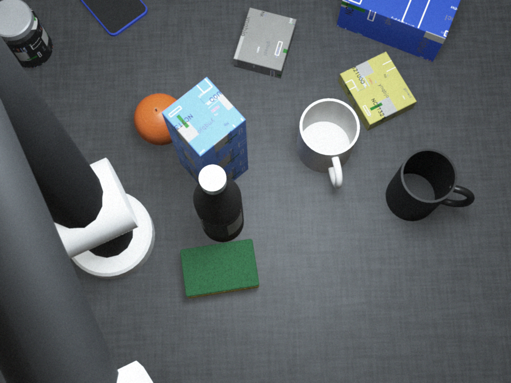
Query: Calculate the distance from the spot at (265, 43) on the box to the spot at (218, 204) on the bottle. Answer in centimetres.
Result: 32.1 cm.
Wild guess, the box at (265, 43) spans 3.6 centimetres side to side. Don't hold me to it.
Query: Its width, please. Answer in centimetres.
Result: 7.5 cm.
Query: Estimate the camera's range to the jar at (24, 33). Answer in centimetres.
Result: 97.3 cm.
